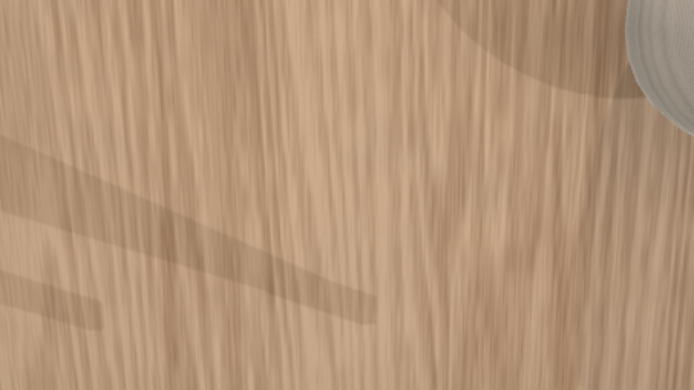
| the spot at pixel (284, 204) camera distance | 7.9 inches |
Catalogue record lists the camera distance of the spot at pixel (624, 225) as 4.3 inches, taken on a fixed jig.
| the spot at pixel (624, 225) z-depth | 4.3 inches |
